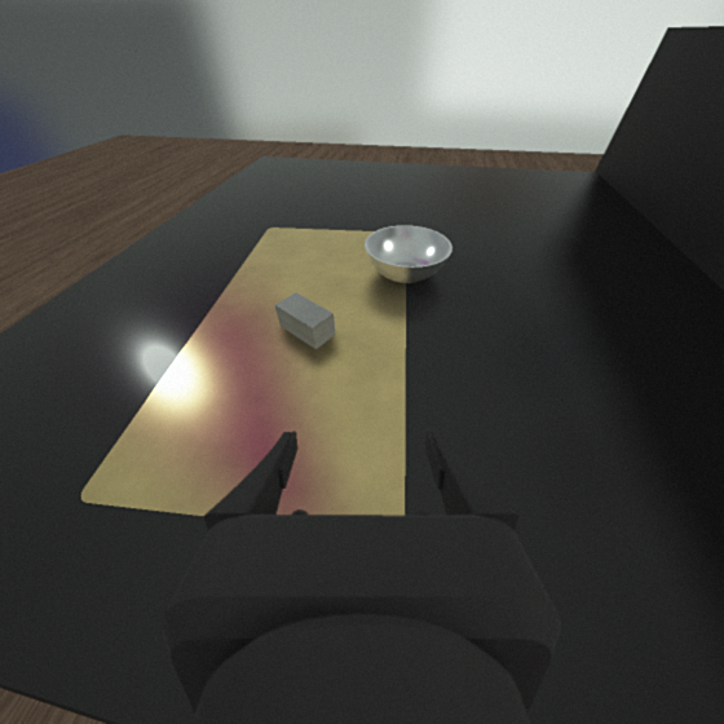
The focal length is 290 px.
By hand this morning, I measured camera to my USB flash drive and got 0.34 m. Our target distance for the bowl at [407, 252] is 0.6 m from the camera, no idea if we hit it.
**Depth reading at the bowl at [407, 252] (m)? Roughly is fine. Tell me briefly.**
Depth: 0.5 m.

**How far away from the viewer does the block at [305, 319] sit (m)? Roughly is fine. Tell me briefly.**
The depth is 0.35 m.

